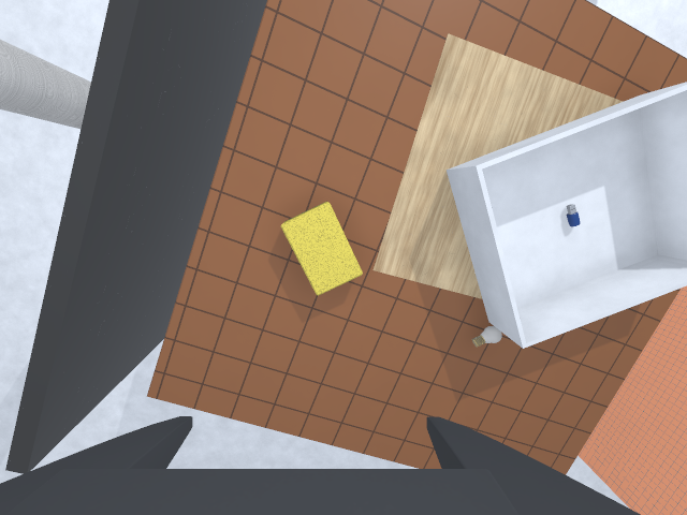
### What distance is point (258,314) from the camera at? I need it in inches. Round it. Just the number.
17

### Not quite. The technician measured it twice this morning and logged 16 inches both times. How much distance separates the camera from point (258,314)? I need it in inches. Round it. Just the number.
16

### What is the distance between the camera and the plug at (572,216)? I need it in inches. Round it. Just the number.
16

